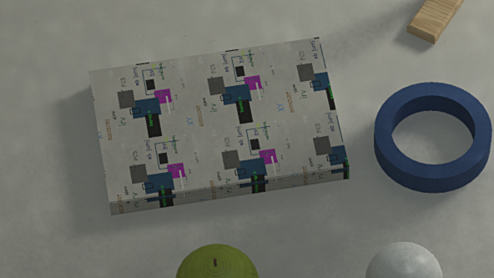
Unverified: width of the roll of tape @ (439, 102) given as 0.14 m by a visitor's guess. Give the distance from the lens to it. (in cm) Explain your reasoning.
True size ≈ 10.5 cm
Edge pixels: (373, 131), (491, 143)
Size in pixels = √((491 − 373)² + (143 − 131)²) = 119 px
Focal length ≈ 2040 px
Depth = focal length × true size / size in pixels = 2040 × 10.5 / 119 = 180.0 cm
